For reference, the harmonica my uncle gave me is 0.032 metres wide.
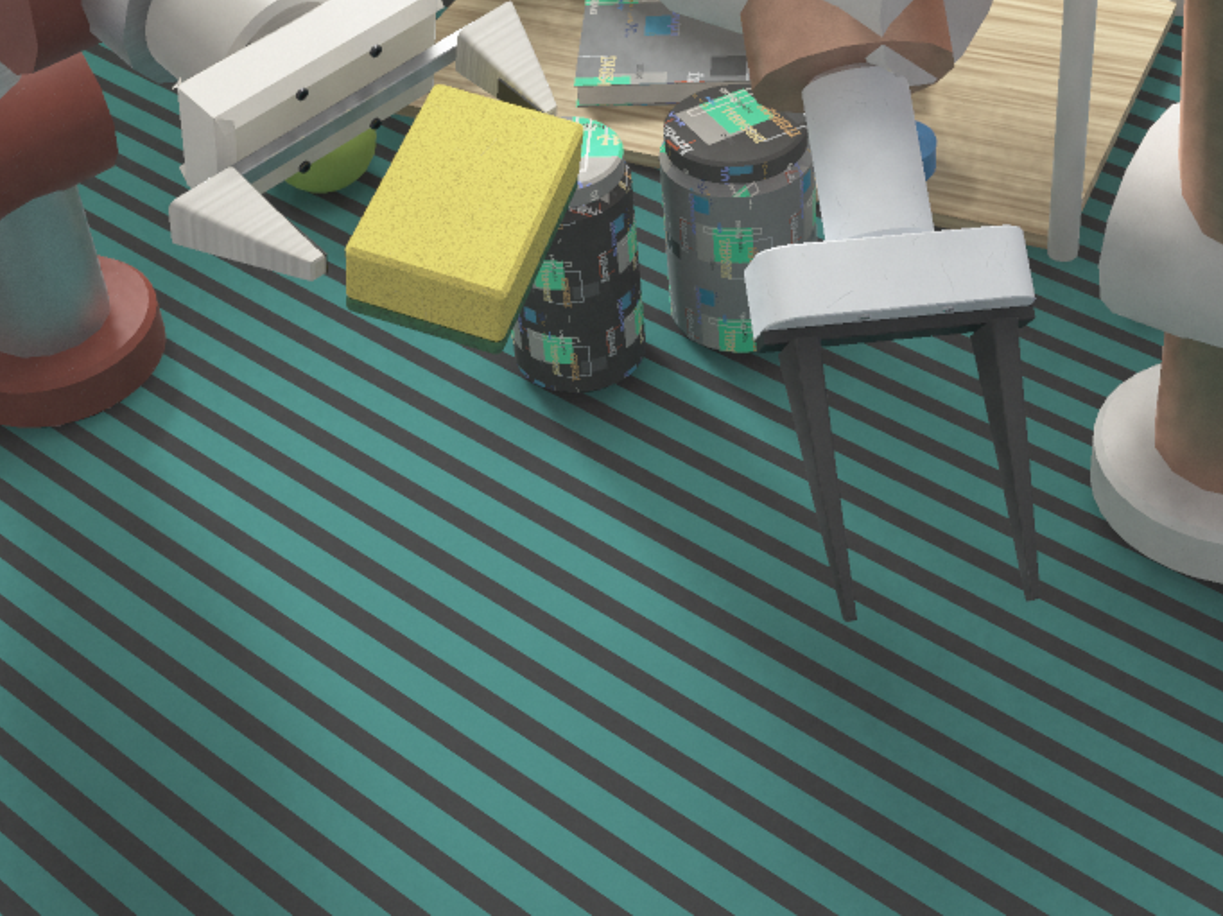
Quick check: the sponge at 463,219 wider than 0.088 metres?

no

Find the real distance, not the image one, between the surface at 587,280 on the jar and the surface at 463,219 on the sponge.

0.452 metres

